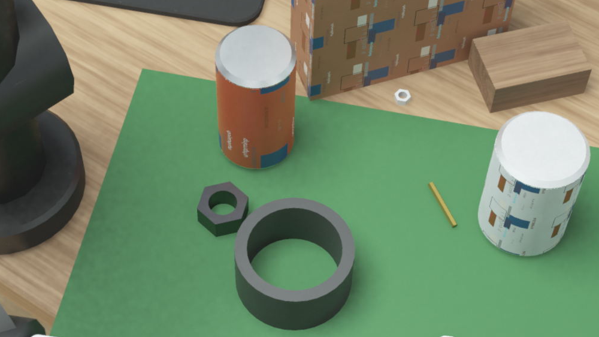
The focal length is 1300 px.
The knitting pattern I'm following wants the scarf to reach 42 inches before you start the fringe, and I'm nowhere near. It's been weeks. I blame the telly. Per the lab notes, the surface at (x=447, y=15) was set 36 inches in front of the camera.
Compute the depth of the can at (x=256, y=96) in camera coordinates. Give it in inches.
Depth: 32.9 inches.
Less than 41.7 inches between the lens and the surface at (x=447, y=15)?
Yes.
